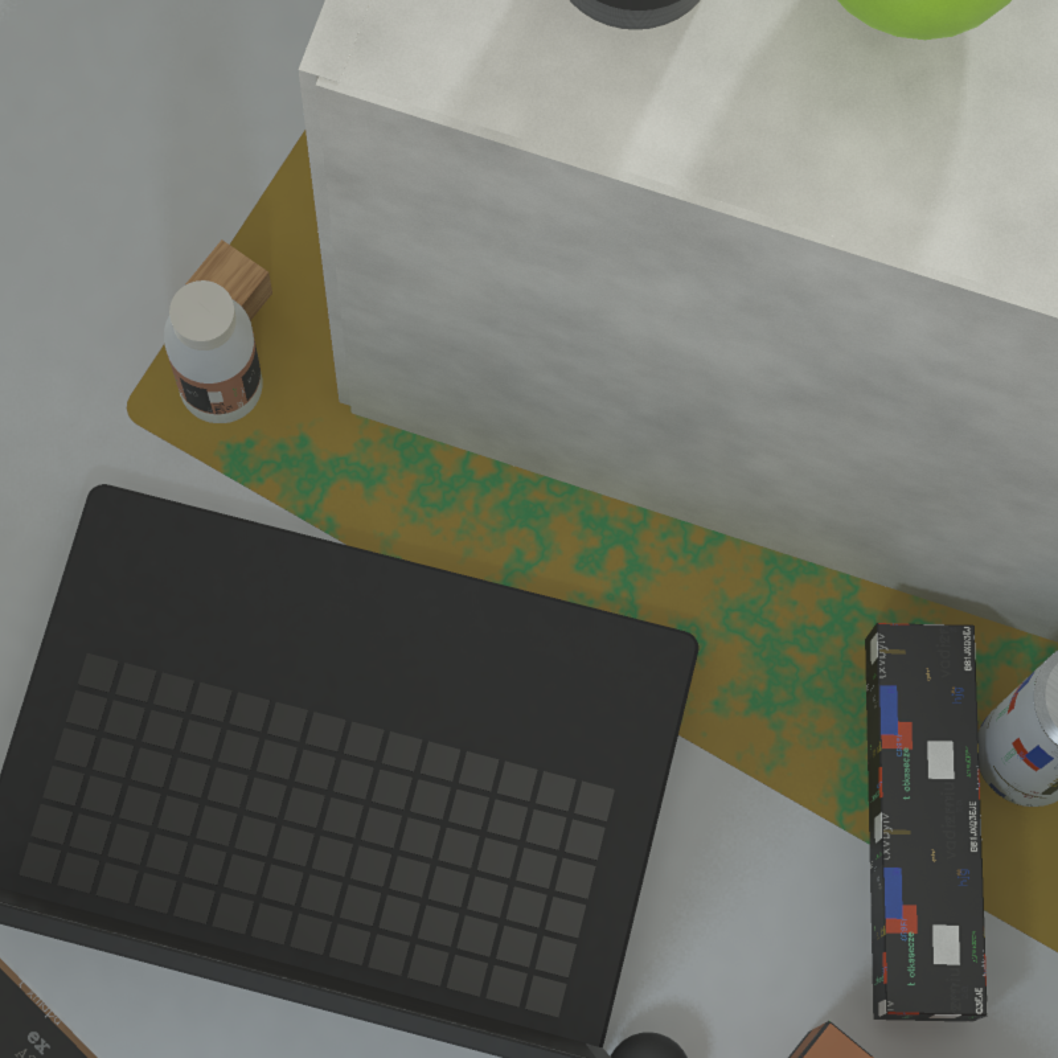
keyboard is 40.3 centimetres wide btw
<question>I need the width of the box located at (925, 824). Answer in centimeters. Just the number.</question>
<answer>5.2</answer>
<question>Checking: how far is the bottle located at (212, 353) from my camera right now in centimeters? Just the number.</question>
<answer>118.5</answer>
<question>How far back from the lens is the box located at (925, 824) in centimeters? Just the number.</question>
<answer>118</answer>
